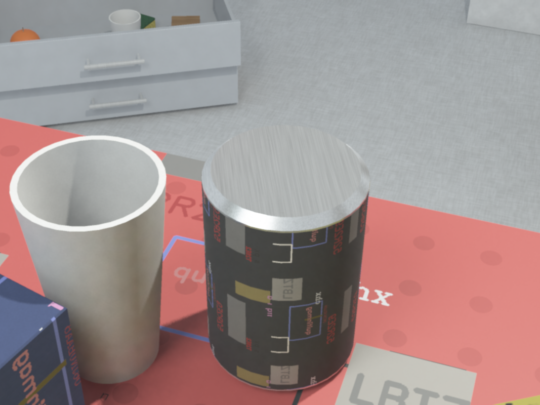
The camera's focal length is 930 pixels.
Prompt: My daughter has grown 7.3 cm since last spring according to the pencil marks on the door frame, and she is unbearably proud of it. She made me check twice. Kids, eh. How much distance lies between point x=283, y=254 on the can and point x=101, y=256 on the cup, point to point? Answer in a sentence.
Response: The vector from point x=283, y=254 on the can to point x=101, y=256 on the cup has a length of 7.6 cm.

